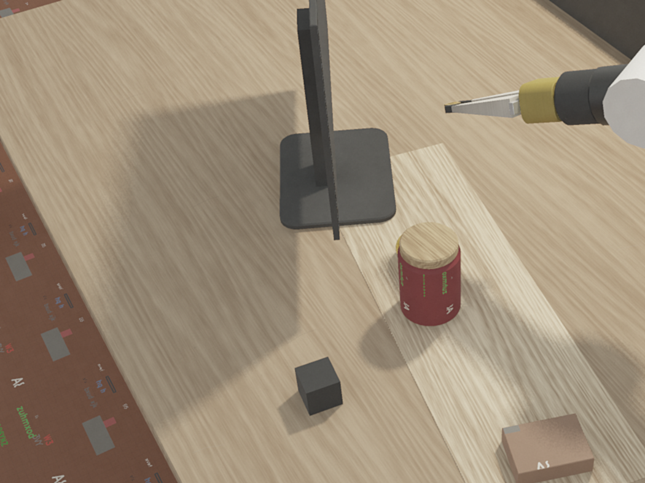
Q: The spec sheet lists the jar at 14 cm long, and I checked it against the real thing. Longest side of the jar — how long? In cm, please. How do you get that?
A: Physical span ~ 14.0 cm (your figure)
There's nothing to calculate: the length is 14.0 cm.
